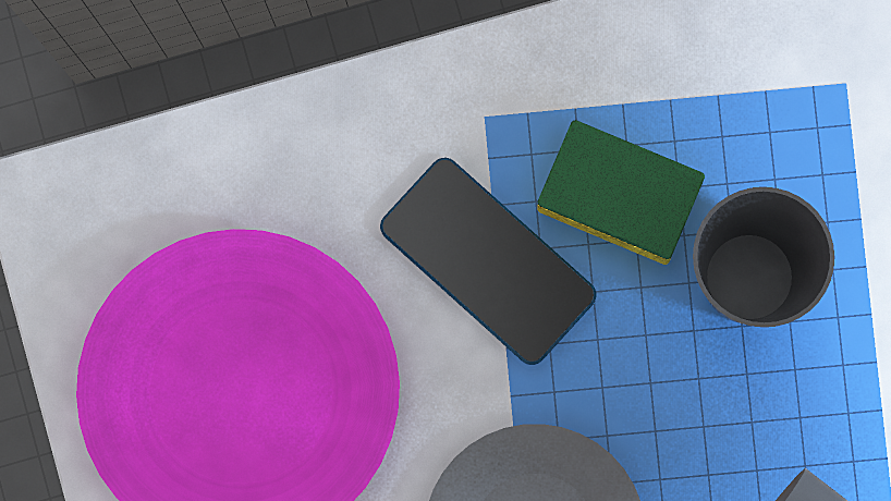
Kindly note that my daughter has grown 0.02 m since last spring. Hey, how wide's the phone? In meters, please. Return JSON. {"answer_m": 0.07}
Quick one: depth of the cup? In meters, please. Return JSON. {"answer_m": 1.73}
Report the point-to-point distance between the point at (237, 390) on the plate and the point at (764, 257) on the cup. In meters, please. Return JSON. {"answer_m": 0.37}
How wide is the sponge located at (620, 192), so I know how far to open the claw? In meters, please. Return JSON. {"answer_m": 0.07}
